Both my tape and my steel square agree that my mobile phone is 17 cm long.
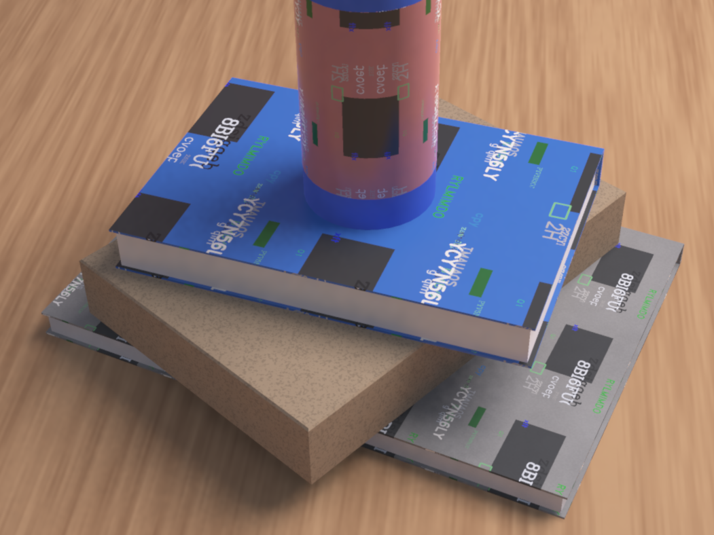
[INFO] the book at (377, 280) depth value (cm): 48
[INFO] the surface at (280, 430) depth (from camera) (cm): 46
